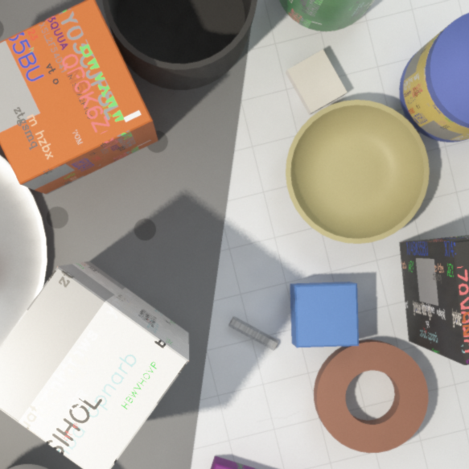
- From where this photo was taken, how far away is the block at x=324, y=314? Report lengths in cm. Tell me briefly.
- The camera is separated from the block at x=324, y=314 by 72.6 centimeters.
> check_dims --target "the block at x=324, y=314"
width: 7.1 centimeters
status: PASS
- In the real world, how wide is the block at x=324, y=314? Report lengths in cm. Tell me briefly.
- In reality, the block at x=324, y=314 is 7.1 centimeters wide.
